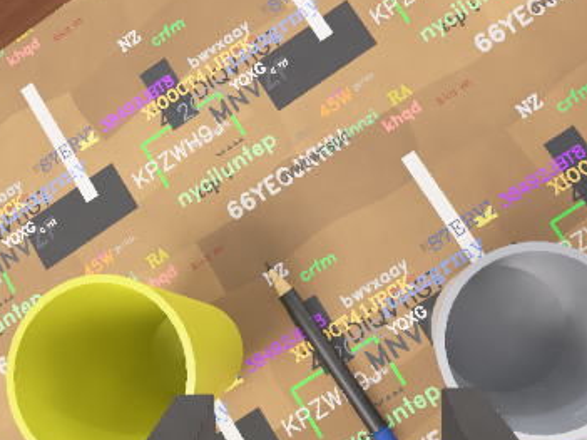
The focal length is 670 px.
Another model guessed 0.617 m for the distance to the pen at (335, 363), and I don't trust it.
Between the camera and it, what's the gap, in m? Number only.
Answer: 0.32
